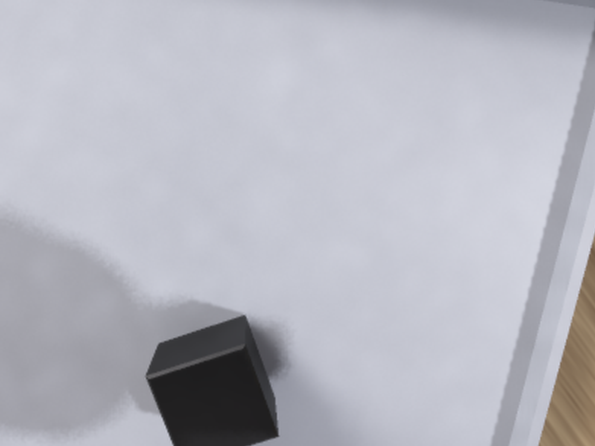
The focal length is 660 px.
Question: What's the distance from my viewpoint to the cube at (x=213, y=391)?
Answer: roughly 17.6 cm

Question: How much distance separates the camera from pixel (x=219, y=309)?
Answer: roughly 20.2 cm

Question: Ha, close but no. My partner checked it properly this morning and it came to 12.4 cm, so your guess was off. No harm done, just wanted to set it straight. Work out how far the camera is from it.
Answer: 12.4 cm

